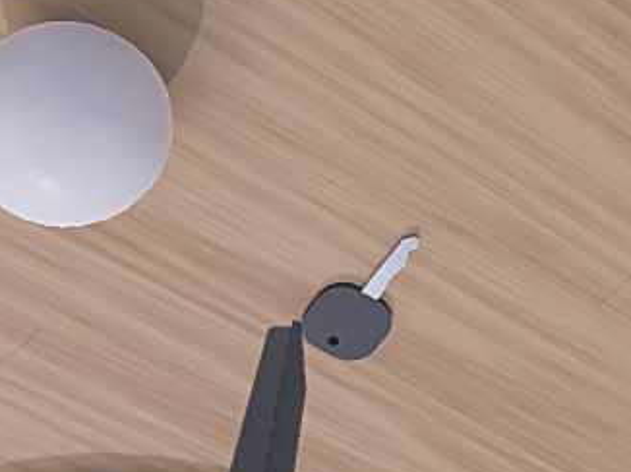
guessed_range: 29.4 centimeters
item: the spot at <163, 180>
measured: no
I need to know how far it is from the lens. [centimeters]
36.3 centimeters.
